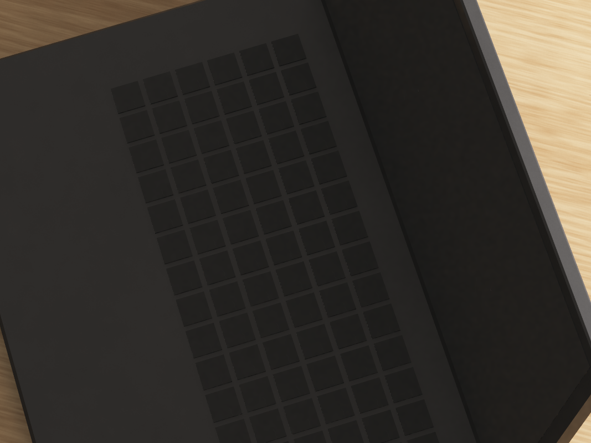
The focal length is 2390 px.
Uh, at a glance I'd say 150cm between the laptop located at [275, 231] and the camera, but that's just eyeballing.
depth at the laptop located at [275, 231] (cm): 131.8
